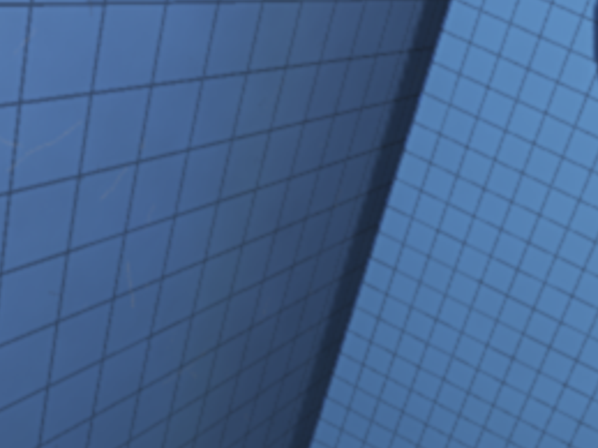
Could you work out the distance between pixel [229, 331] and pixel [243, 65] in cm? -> 17.2
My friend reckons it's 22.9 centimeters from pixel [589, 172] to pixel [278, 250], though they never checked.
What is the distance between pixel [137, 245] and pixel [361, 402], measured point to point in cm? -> 14.3
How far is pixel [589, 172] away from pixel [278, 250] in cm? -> 22.2
